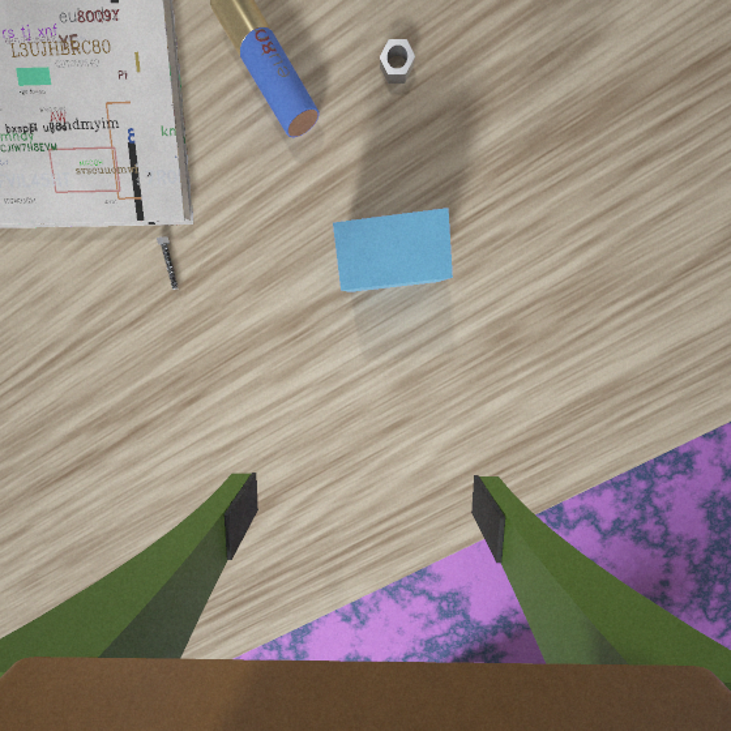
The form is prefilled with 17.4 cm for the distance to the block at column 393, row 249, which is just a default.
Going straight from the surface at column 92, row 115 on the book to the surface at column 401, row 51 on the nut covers 17.3 cm.
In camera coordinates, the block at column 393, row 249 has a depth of 16.6 cm.
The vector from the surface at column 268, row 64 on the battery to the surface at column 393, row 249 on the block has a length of 11.6 cm.
